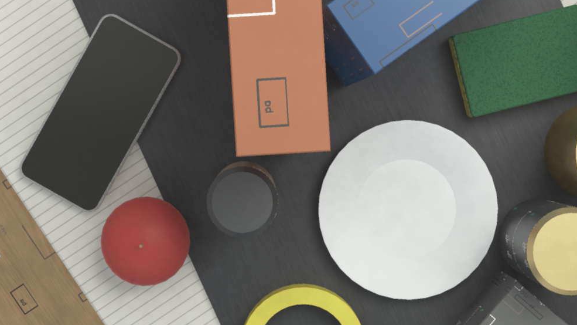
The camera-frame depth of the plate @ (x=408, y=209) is 1.088 m.
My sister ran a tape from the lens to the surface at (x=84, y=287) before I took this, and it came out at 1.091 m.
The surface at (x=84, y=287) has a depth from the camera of 1.091 m.
